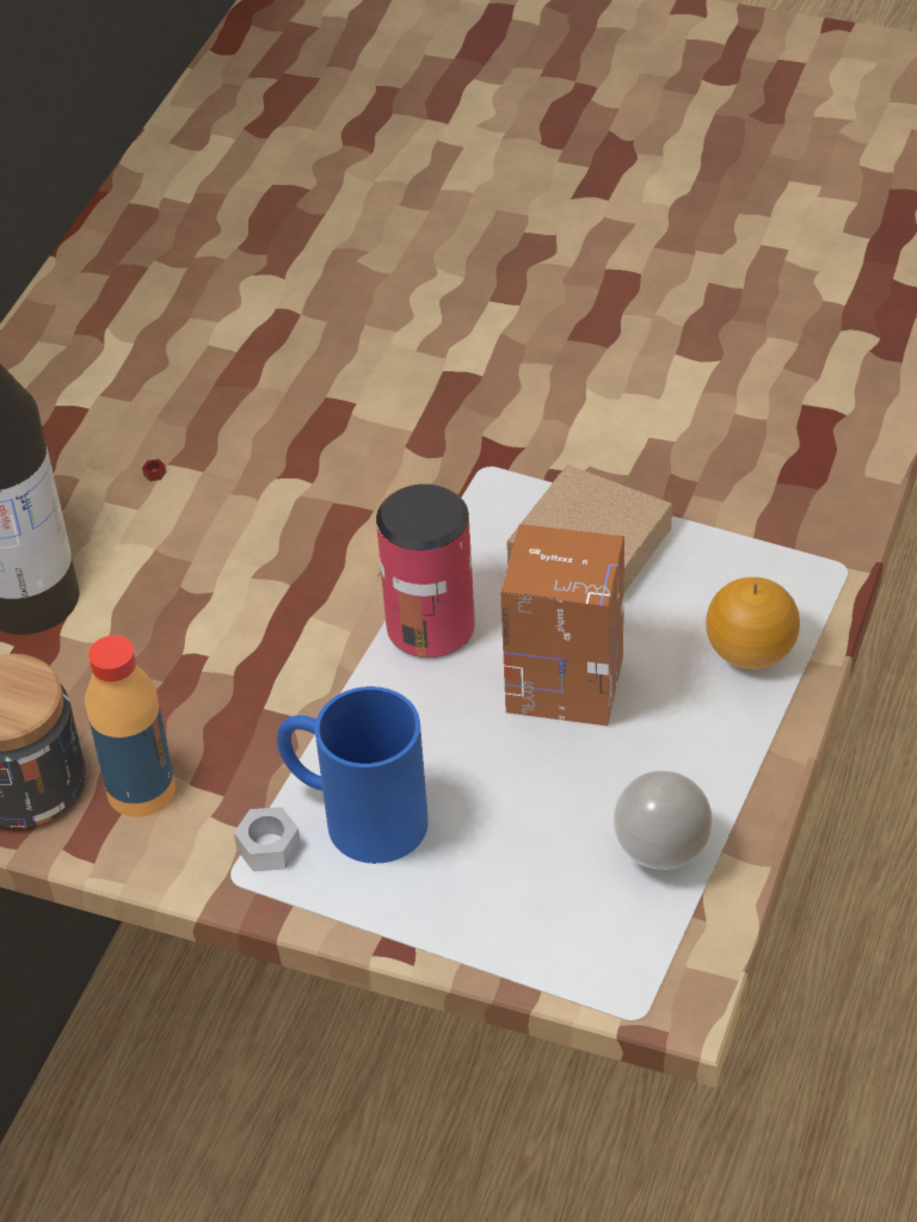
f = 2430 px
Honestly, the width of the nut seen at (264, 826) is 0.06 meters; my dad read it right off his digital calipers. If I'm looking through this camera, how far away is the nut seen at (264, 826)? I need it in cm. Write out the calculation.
Real span = 6.0 cm (from the question)
Endpoints: (236, 841), (299, 836)
Span in pixels = √((299 − 236)² + (841 − 836)²) = 63 px
Depth = focal length × real span ÷ span in pixels = 2430 × 6.0 ÷ 63 = 231.4 cm
